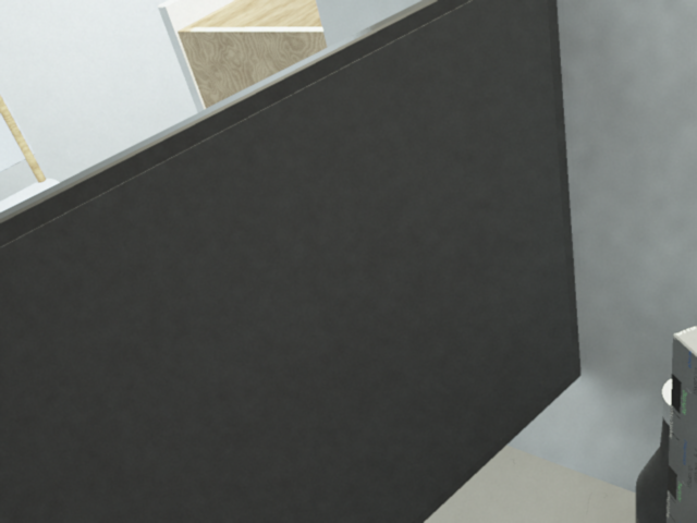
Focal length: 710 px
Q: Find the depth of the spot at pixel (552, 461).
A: 66.7 centimetres
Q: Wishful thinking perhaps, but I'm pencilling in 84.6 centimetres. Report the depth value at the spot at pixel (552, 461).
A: 66.7 centimetres
